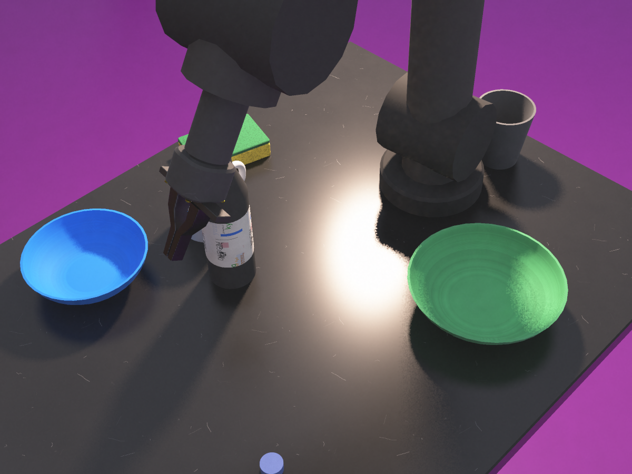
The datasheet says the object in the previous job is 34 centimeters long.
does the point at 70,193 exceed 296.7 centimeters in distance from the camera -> nope
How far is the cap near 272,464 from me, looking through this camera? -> 86.8 centimeters
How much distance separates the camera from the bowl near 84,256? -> 108.9 centimeters
